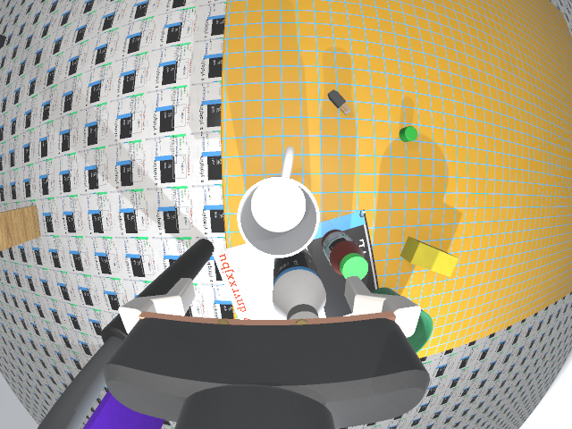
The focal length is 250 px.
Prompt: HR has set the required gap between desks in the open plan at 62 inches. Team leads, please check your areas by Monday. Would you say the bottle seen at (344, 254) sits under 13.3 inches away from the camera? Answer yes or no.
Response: yes

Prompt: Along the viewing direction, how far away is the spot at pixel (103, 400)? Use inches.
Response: 25.6 inches

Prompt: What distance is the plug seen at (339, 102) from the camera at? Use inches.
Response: 12.5 inches

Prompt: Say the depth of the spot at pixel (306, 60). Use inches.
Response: 12.4 inches

